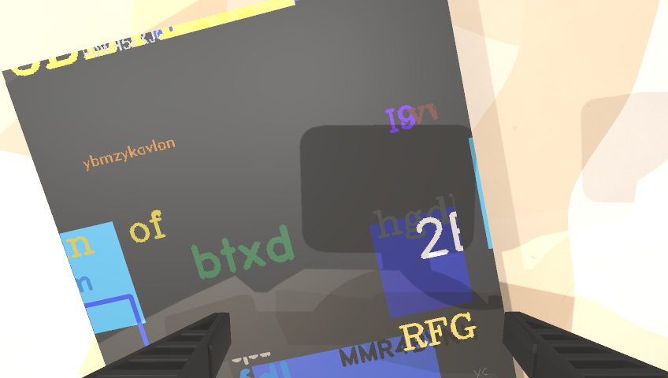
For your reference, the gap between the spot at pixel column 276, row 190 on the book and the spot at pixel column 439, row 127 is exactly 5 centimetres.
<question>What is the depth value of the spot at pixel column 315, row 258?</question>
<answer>12 centimetres</answer>
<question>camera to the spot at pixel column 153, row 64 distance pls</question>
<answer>11 centimetres</answer>
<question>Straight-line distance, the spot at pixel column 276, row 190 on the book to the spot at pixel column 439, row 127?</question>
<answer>5 centimetres</answer>
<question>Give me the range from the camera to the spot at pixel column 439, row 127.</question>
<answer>11 centimetres</answer>
